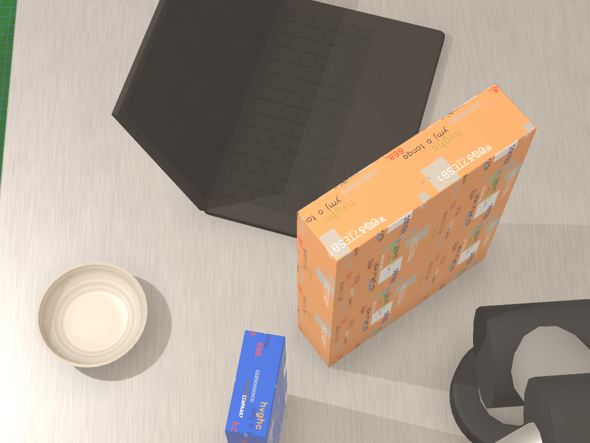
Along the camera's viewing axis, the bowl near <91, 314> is 113cm out.
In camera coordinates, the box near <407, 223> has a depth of 88cm.
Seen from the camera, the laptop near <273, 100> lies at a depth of 123cm.
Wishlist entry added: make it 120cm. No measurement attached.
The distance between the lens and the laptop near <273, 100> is 123cm.
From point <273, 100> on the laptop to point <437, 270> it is 30cm.
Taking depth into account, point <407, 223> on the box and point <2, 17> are 173cm apart.
